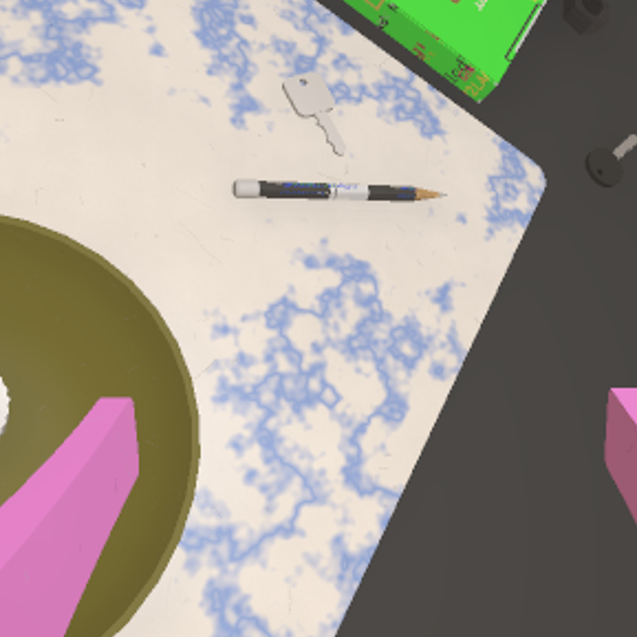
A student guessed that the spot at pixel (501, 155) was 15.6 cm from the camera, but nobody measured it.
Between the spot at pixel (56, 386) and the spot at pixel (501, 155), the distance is 26.2 cm.
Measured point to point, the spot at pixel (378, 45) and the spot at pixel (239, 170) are 11.9 cm apart.
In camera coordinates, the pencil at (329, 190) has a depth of 40.5 cm.
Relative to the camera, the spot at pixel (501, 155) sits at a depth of 45.9 cm.
